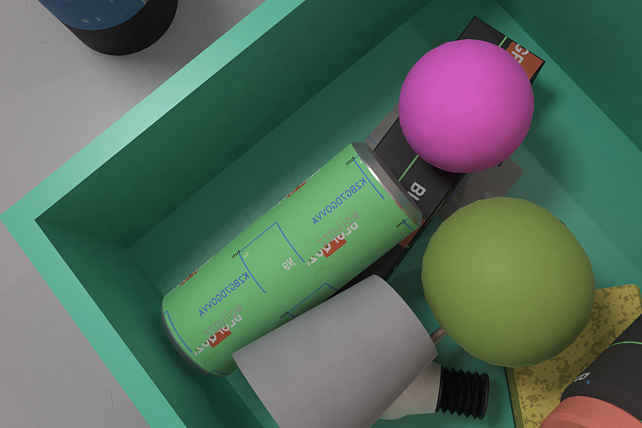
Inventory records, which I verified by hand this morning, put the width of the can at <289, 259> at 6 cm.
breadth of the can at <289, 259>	6 cm.
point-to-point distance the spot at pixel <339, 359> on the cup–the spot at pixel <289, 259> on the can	6 cm.
